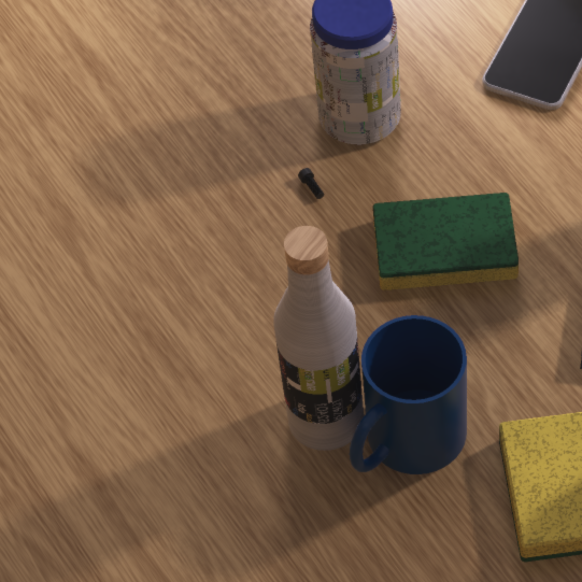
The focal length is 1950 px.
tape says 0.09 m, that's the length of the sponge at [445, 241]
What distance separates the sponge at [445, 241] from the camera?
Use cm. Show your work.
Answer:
Physical span ~ 9.0 cm (from the question)
Endpoints: (377, 247), (514, 235)
Apparent span = sqrt((514 - 377)**2 + (247 - 235)**2) = 138 px
Distance = focal length * physical span / apparent span = 1950 * 9.0 / 138 = 127.2 cm
